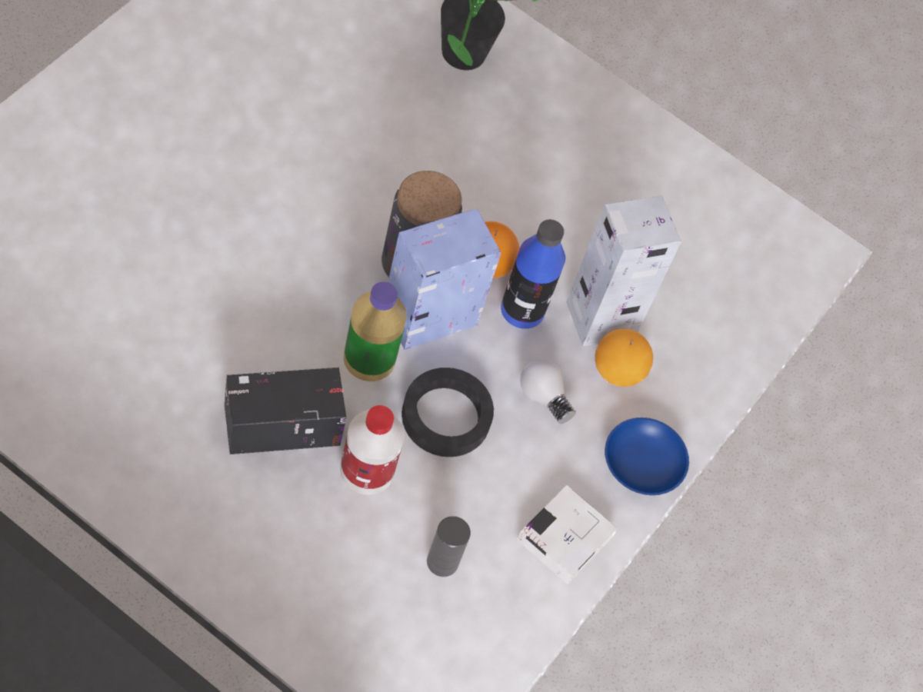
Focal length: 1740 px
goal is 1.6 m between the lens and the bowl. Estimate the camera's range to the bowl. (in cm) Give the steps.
Physical size ≈ 10.1 cm
Endpoints: (616, 426), (677, 487)
Size in pixels = √((677 − 616)² + (487 − 426)²) = 86 px
Depth = focal length × physical size / size in pixels = 1740 × 10.1 / 86 = 204.3 cm
